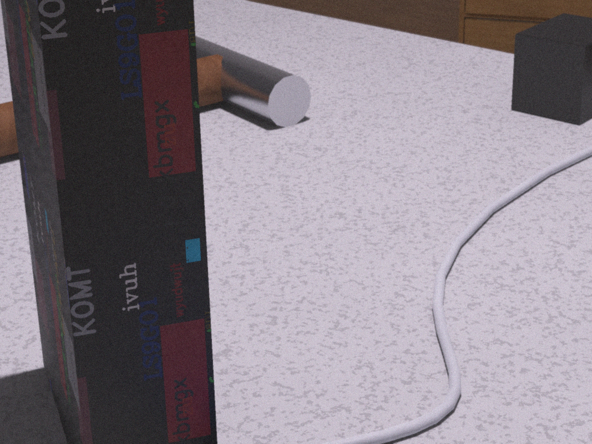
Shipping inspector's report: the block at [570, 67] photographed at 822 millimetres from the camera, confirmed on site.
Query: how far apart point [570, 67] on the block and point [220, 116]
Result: About 235 millimetres.
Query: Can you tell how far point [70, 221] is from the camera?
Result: About 407 millimetres.
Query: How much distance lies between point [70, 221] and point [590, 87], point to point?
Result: About 507 millimetres.
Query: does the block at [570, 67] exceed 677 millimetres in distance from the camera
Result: Yep.
